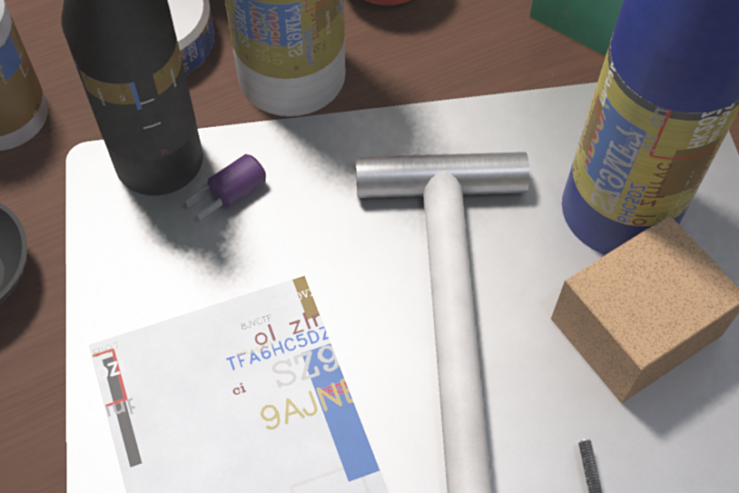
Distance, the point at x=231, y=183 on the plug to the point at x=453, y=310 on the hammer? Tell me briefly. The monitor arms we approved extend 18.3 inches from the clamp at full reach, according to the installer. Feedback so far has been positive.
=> About 6.5 inches.
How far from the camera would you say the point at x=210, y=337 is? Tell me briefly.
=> 23.9 inches or so.
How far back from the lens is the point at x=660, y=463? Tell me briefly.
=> 22.9 inches from the camera.
